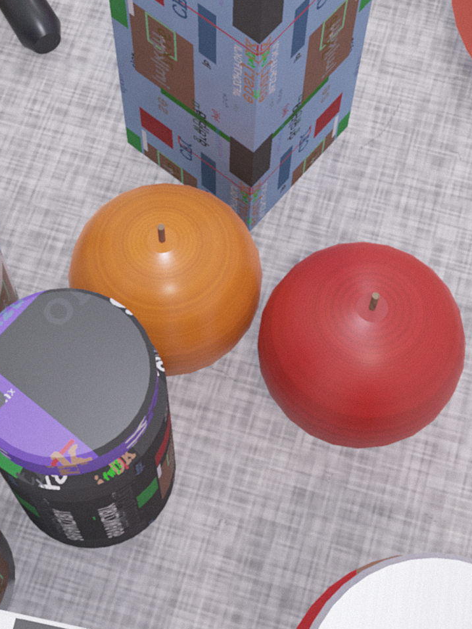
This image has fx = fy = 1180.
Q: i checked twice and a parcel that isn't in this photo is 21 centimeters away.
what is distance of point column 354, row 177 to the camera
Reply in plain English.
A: Estimated at 50.6 centimeters.
